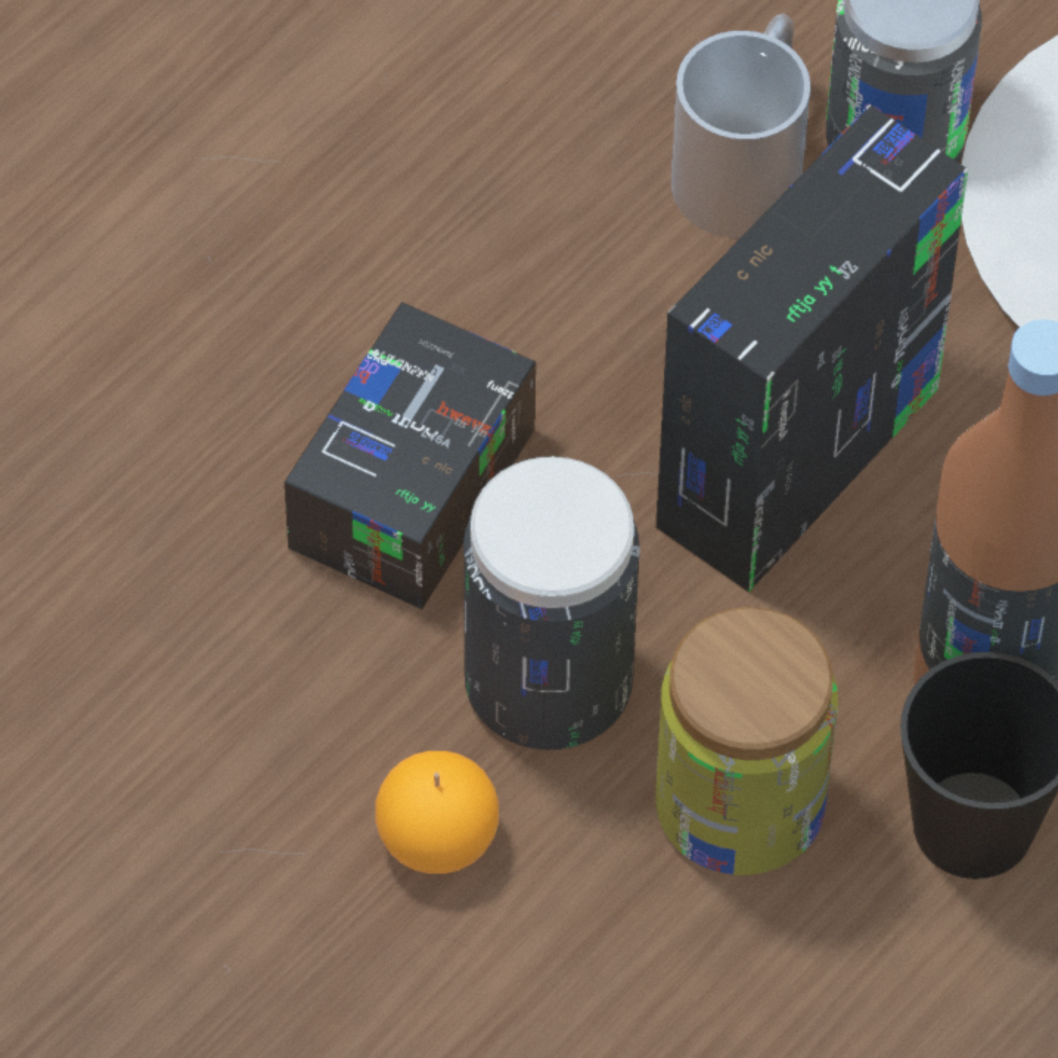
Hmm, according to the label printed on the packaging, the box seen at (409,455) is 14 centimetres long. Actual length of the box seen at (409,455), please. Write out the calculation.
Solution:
True size = 14.0 cm (as stated)
There's nothing to calculate: the length is 14.0 cm.
